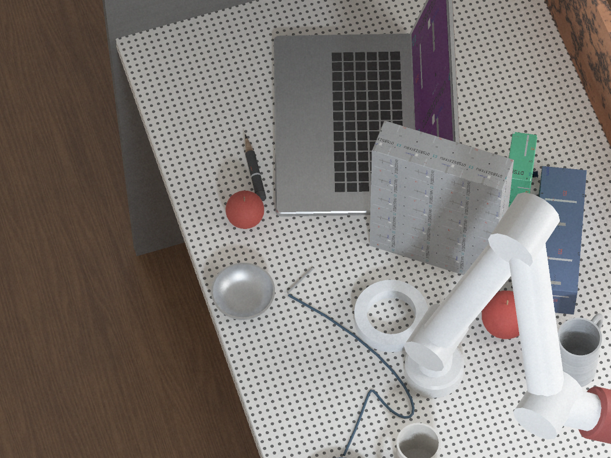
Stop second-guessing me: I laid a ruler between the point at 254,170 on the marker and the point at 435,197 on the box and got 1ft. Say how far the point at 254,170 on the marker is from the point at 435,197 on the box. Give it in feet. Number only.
1
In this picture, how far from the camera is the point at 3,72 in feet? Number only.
14.2
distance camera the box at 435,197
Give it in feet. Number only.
10.9
